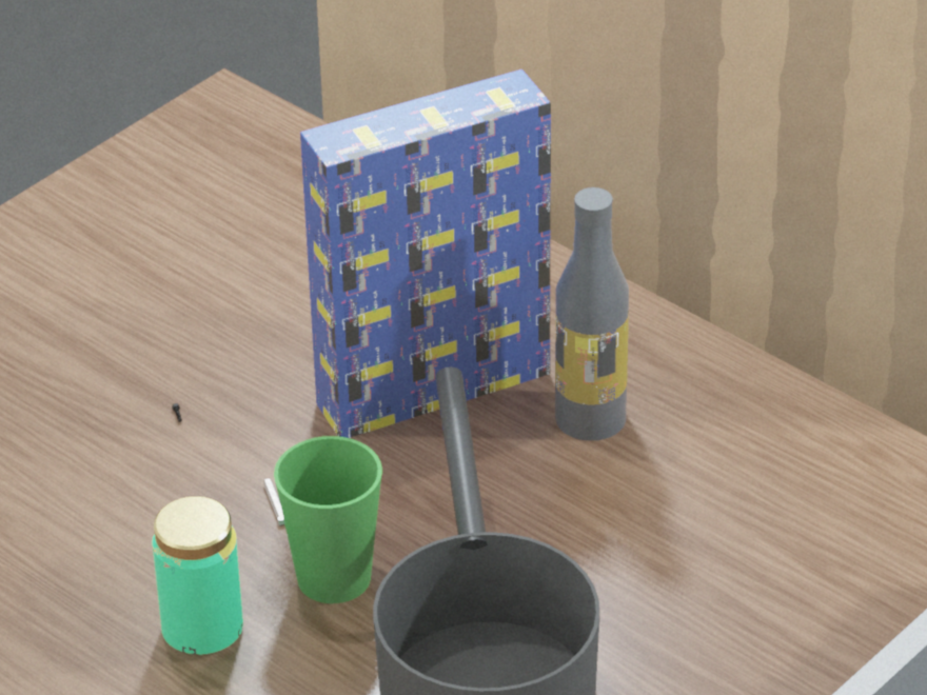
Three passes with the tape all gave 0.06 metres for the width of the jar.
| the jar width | 0.06 metres |
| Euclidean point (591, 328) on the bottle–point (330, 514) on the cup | 0.27 metres |
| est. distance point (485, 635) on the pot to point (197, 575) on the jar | 0.22 metres |
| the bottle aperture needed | 0.06 metres |
